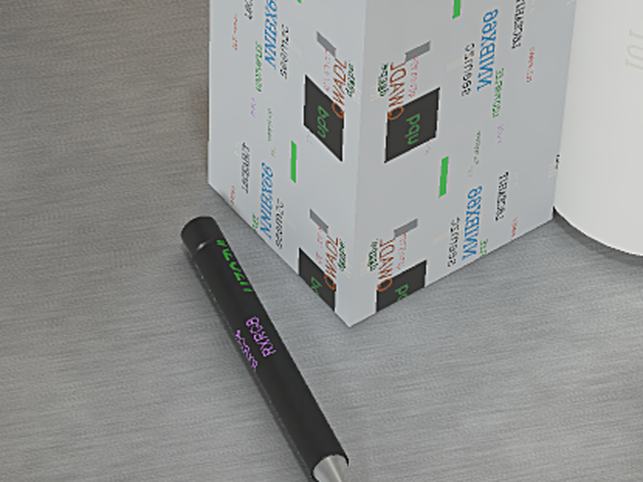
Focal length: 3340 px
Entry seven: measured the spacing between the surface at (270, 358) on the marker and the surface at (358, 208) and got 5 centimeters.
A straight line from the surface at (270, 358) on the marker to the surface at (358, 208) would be 5 centimeters long.
